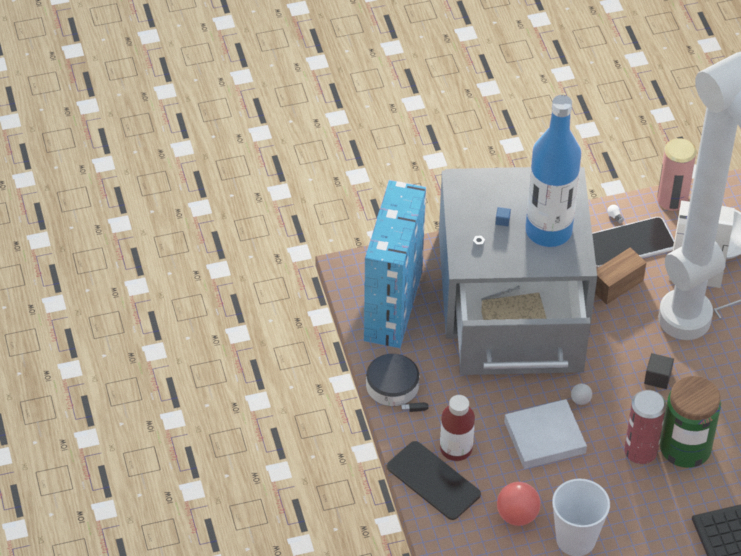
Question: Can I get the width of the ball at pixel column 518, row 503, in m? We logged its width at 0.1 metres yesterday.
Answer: 0.1

